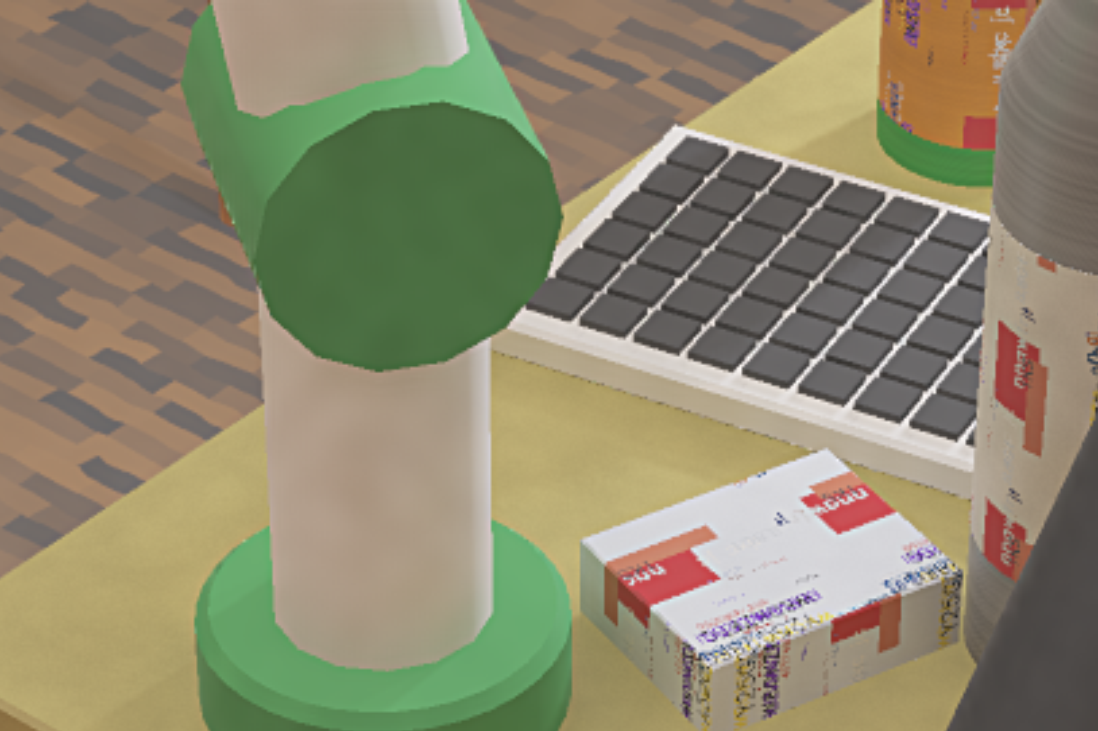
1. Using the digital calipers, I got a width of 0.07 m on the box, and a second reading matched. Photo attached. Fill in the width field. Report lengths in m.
0.07 m, as you mentioned.
